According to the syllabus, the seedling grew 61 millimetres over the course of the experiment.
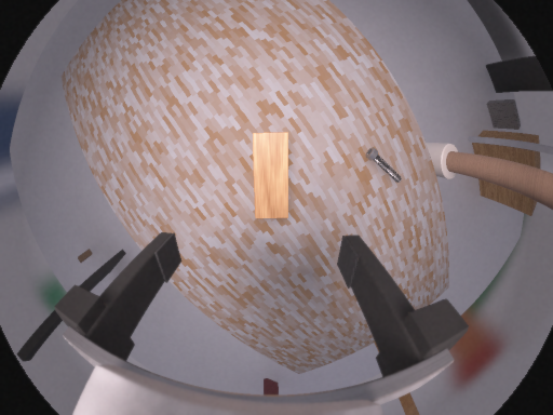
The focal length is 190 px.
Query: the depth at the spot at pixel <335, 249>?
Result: 378 millimetres
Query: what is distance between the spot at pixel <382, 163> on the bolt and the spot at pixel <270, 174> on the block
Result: 214 millimetres
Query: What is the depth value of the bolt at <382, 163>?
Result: 309 millimetres
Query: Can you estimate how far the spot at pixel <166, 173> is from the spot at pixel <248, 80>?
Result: 236 millimetres
